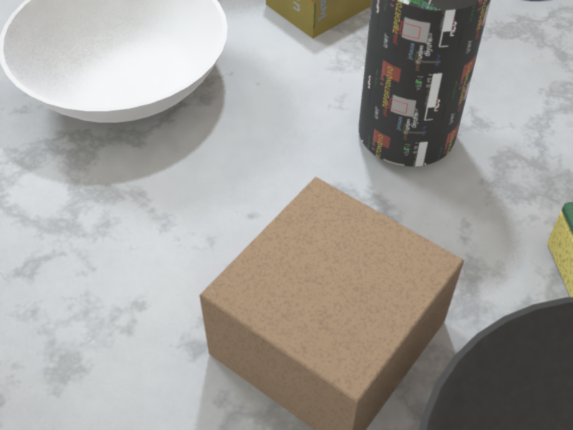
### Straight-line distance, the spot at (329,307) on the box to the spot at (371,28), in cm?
17 centimeters.

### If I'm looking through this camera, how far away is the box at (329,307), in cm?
35.6 centimeters.

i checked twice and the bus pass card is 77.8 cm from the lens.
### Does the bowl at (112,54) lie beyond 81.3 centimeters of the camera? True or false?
False.

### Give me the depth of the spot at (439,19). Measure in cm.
39.5 centimeters.

